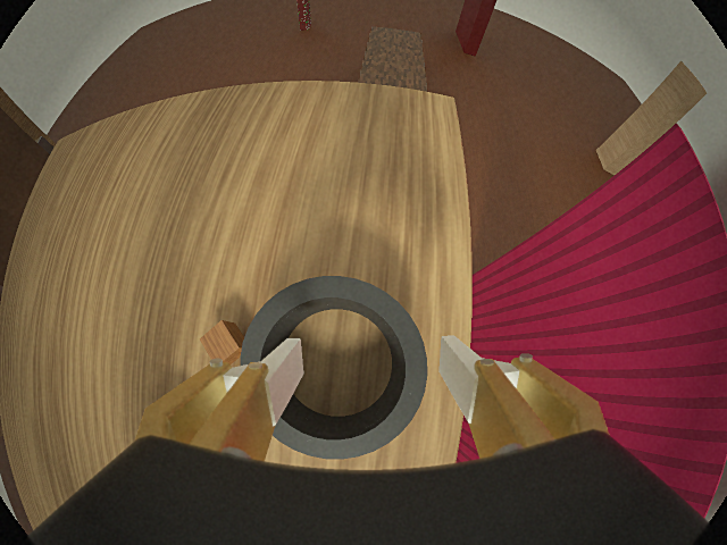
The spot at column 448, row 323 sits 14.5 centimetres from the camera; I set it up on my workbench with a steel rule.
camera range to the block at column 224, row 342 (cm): 12
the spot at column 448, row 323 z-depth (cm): 14.5
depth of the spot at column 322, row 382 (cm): 13.4
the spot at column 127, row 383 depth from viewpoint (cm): 12.2
